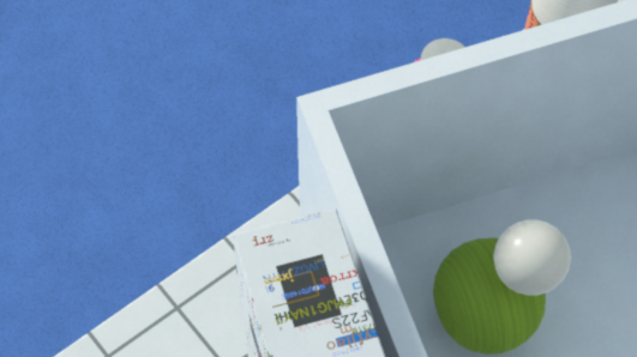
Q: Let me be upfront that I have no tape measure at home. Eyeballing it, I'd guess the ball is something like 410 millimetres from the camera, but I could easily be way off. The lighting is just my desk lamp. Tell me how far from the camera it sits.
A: 778 millimetres
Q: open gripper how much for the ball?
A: 42 millimetres
